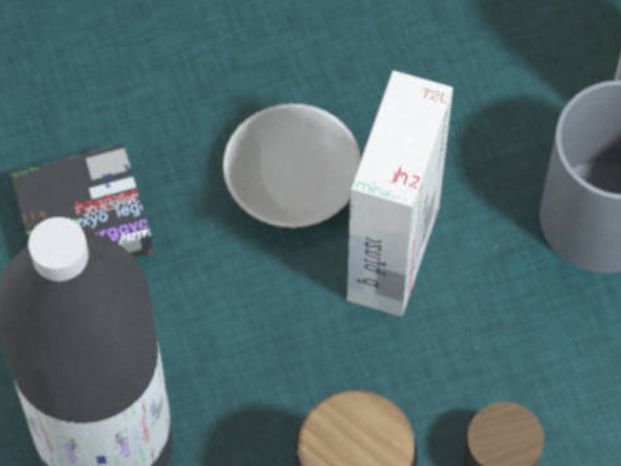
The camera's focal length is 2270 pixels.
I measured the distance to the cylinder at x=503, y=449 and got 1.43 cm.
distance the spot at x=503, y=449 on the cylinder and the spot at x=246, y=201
About 0.25 metres.

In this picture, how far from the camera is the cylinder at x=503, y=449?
About 1.43 metres, going by the photo. Is 1.43 cm a typo?

